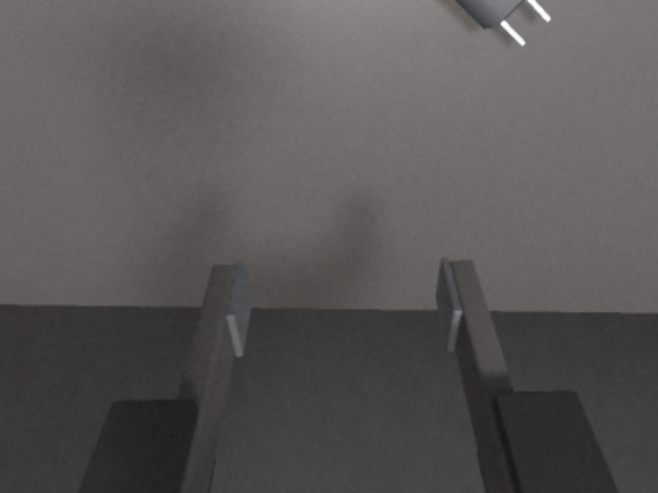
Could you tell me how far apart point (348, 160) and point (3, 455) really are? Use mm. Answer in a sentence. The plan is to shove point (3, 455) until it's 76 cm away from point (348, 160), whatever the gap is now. I'd say 550 millimetres.
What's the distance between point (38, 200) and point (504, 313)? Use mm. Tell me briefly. Roughly 620 millimetres in a straight line.
